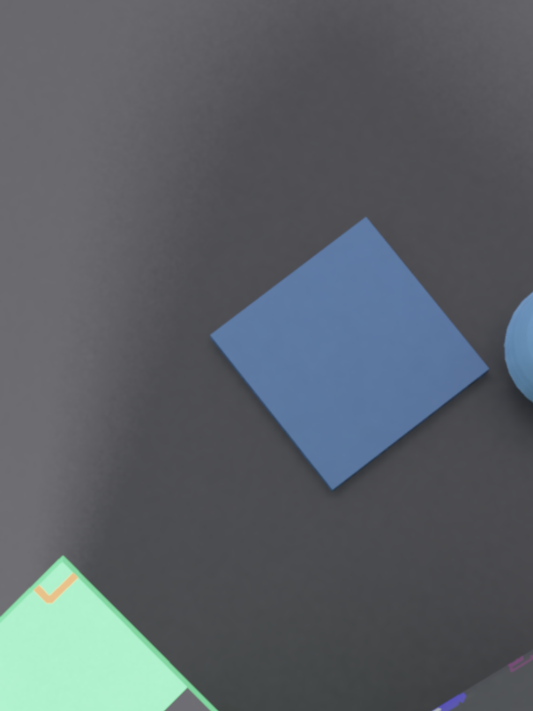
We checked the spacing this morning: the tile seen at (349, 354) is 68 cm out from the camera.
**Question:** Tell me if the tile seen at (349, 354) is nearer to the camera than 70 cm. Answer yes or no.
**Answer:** Yes

